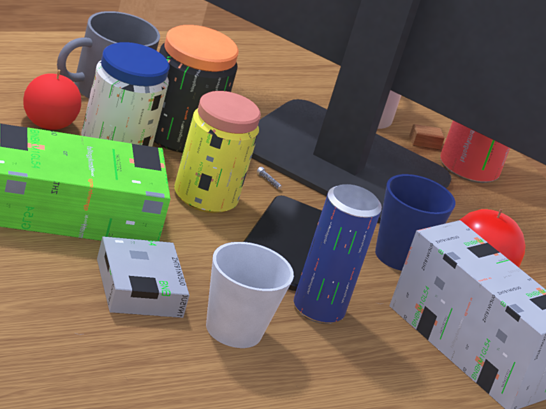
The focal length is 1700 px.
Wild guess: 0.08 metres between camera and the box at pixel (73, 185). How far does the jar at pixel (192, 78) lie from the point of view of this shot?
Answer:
Roughly 1.82 metres.
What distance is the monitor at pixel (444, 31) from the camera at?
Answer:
Roughly 1.82 metres.
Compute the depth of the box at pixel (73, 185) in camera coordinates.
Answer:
Roughly 1.64 metres.
